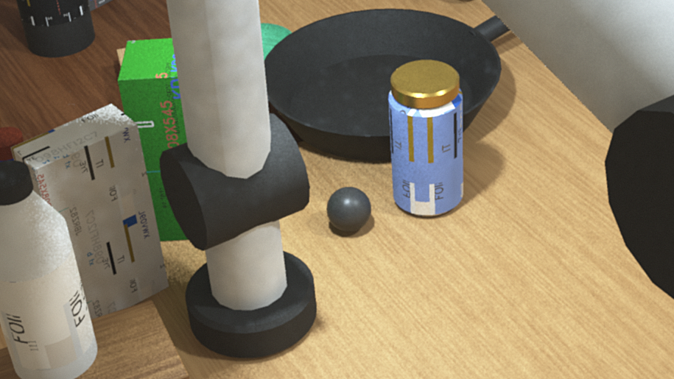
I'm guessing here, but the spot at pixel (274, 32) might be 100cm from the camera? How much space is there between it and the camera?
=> Estimated at 137.2cm.
